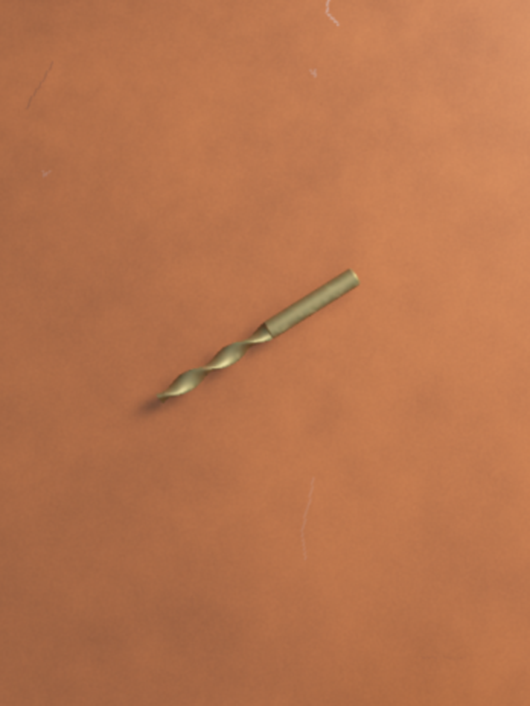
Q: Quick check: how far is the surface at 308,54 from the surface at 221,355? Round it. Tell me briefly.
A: About 10 cm apart.
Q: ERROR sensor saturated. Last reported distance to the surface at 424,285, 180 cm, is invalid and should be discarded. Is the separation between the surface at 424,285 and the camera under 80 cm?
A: Yes
